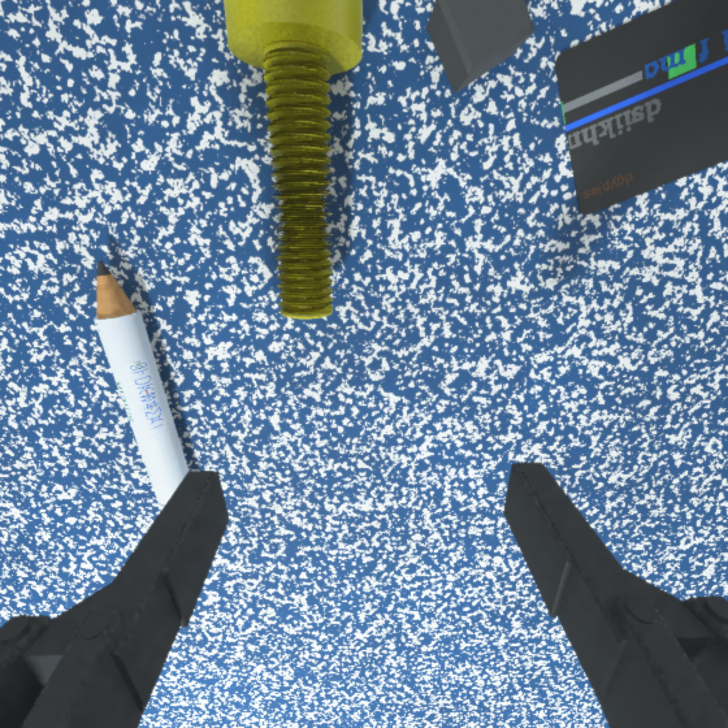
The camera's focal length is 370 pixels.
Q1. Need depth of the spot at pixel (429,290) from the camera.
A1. 6in

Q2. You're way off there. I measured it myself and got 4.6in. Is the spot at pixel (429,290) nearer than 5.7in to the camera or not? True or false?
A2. true

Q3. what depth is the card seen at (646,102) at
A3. 3.9in

